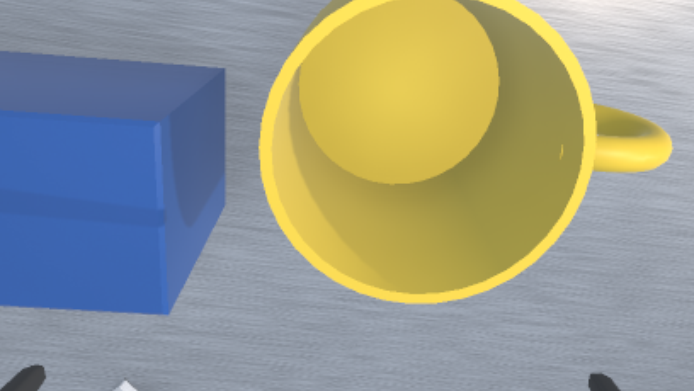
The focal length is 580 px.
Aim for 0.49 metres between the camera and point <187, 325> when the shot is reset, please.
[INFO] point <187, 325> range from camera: 0.26 metres
